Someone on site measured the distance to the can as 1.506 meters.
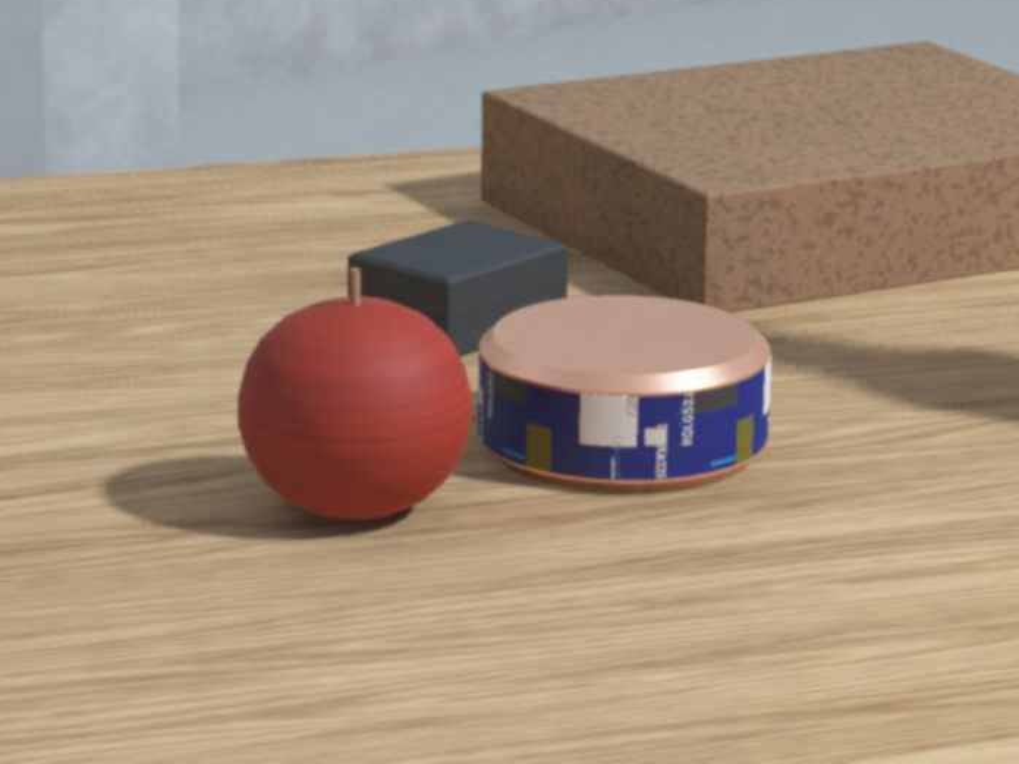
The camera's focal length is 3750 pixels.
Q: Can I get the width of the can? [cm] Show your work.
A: Distance ≈ 150.6 cm (from the question)
Edges: (478, 394), (769, 394)
Size in the image = 769 − 478 = 291 px
Real size = distance × size in the image ÷ focal length = 150.6 × 291 ÷ 3750 = 11.7 cm
